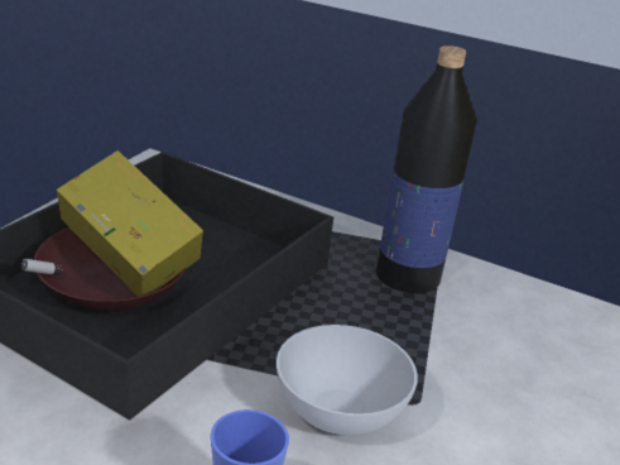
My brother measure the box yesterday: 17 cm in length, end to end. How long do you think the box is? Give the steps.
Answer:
Physical span: about 17.0 cm, as given
There's nothing to calculate: the length is 17.0 cm.
